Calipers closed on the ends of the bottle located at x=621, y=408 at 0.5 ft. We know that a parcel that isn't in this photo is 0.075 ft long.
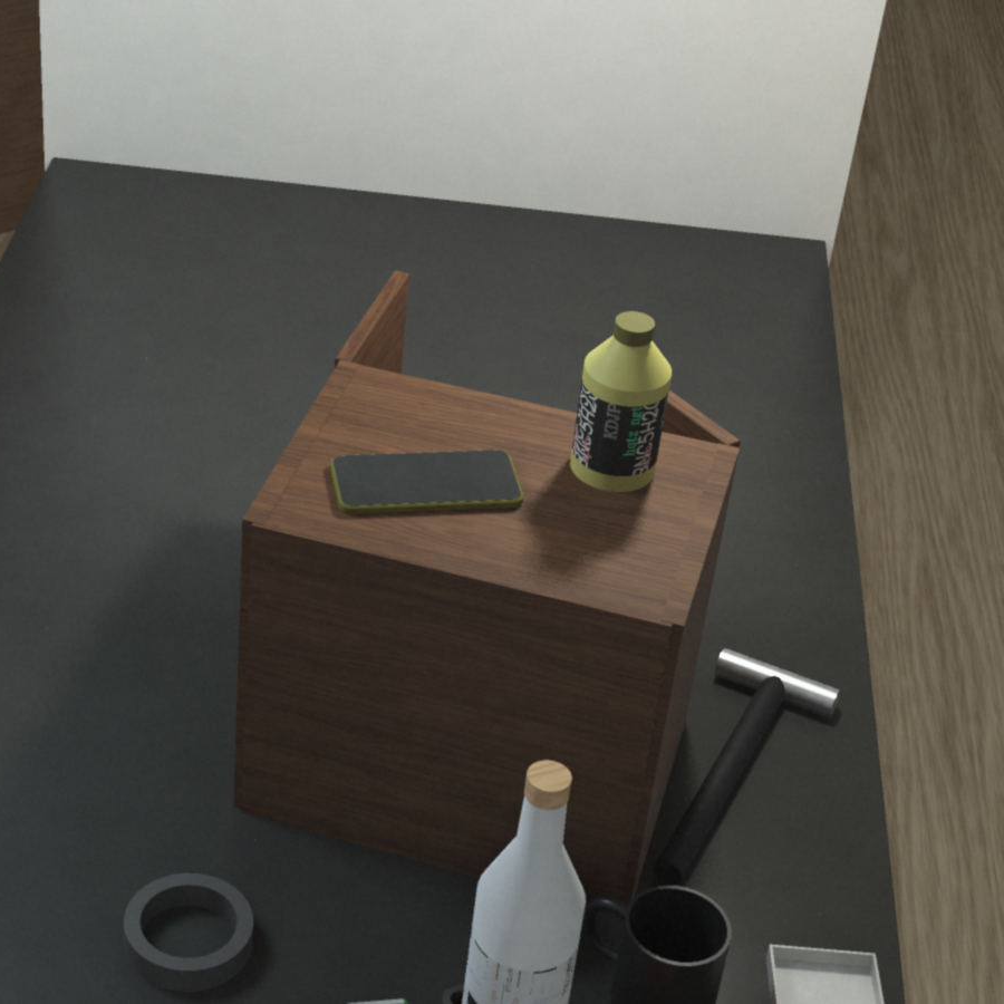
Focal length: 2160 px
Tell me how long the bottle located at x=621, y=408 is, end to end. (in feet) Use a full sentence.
The overall length of the bottle located at x=621, y=408 works out to 0.5 ft.
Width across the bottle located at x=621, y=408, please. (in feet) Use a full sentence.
The width of the bottle located at x=621, y=408 is 0.2 ft.
